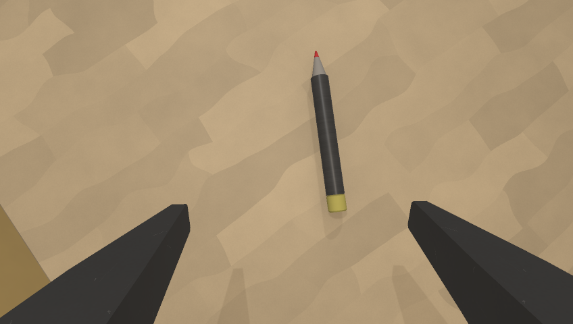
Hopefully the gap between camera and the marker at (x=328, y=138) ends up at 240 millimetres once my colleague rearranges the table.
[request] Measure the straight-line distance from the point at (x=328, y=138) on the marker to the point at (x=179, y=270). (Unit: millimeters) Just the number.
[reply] 137
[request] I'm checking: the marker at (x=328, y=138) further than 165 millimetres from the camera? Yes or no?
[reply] Yes
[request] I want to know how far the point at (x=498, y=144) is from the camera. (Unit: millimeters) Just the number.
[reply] 228
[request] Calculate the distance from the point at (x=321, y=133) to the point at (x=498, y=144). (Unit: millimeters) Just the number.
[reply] 137
